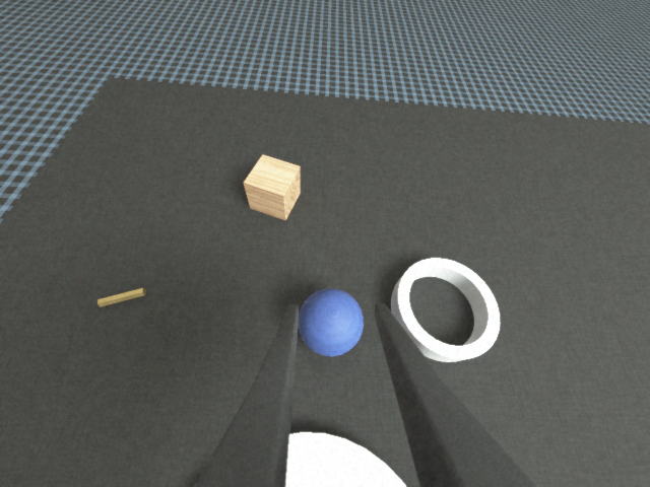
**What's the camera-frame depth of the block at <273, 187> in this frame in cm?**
About 28.2 cm

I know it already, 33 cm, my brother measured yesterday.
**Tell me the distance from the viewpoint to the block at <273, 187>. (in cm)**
33 cm

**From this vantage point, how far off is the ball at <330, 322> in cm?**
About 24.3 cm

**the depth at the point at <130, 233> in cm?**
About 34.4 cm

